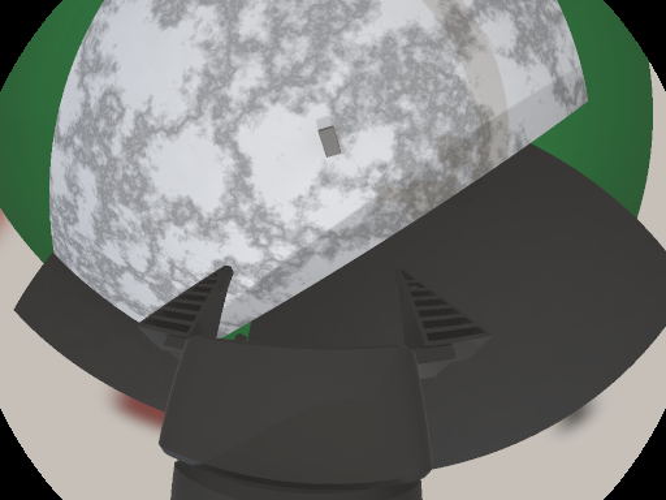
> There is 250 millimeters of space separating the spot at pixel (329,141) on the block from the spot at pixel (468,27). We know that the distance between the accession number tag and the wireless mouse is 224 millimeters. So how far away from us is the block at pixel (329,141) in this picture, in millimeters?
252 millimeters
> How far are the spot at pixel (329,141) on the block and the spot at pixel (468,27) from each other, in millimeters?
250 millimeters
